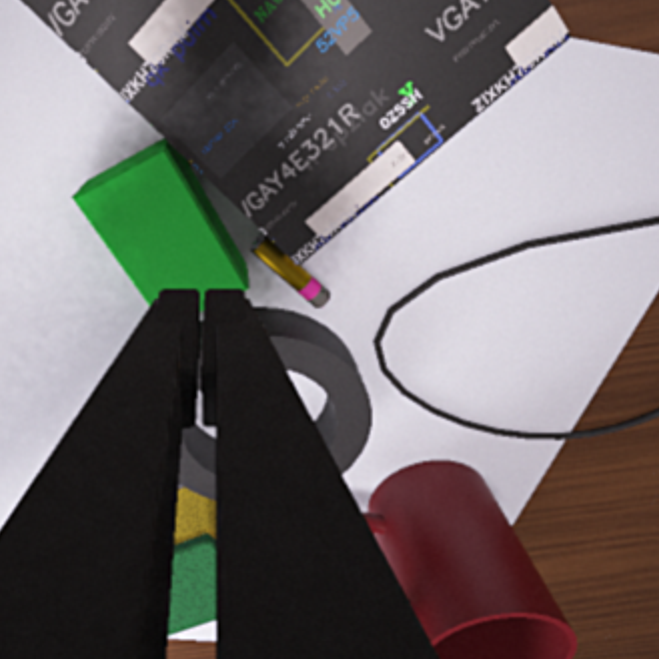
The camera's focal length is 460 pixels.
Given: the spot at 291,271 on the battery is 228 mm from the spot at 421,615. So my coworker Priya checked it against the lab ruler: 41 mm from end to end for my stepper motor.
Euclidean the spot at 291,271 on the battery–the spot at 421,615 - 228 mm
